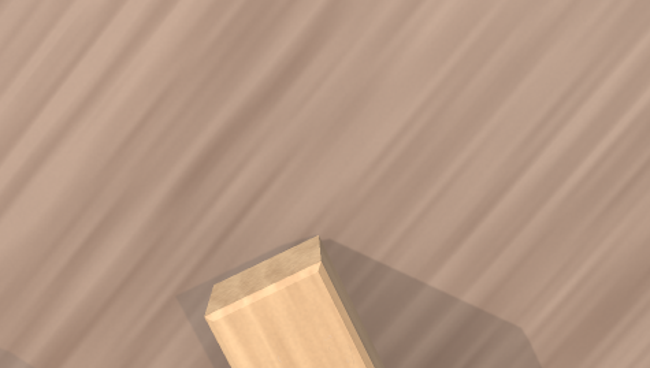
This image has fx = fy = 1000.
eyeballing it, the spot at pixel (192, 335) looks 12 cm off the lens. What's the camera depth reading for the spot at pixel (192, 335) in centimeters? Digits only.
22
